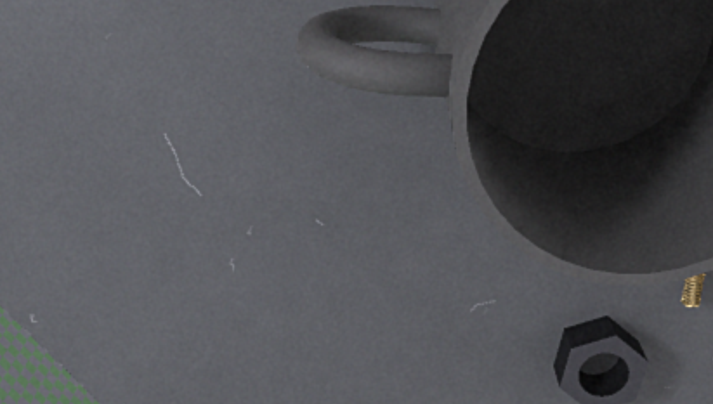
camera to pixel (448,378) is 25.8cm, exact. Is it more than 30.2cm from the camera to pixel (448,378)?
No
